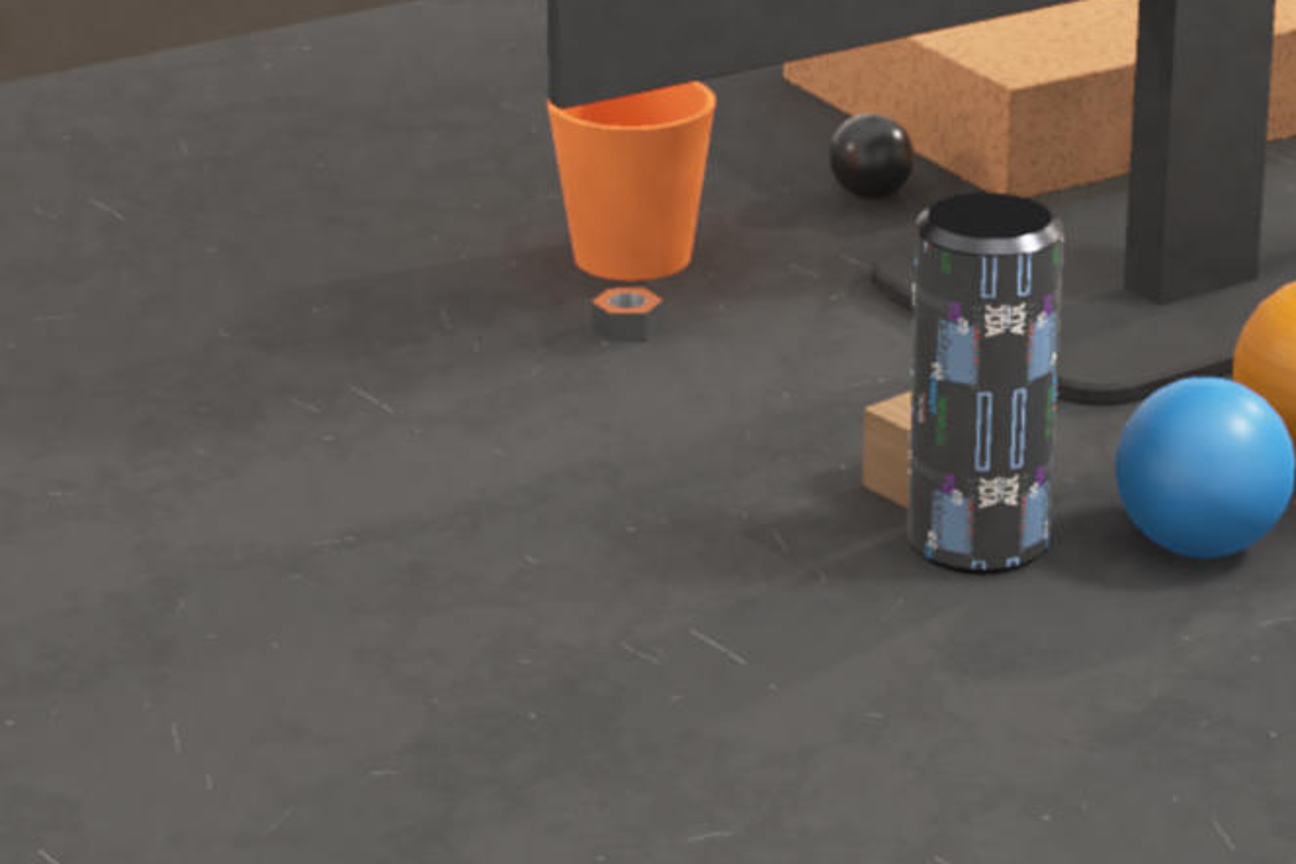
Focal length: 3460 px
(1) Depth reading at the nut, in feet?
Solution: 4.8 feet
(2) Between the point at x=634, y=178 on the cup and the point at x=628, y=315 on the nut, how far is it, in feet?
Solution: 0.2 feet
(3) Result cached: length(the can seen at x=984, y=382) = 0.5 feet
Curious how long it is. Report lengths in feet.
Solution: 0.5 feet
